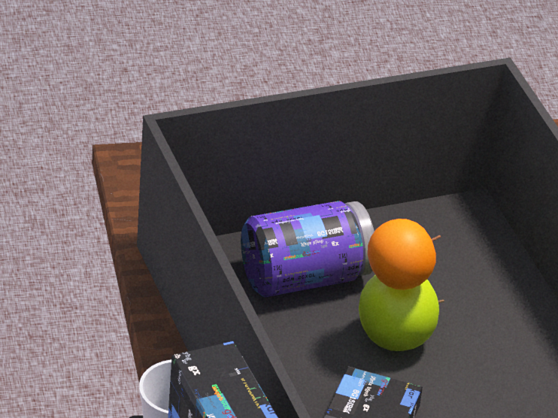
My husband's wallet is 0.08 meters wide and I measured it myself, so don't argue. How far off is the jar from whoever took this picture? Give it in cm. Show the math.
Real span ≈ 8.1 cm
Edge pixels: (301, 208), (315, 287)
Span in the image = √((315 − 301)² + (287 − 208)²) = 80 px
Focal length ≈ 2690 px
Depth = focal length × real span / span in the image = 2690 × 8.1 / 80 = 272.4 cm
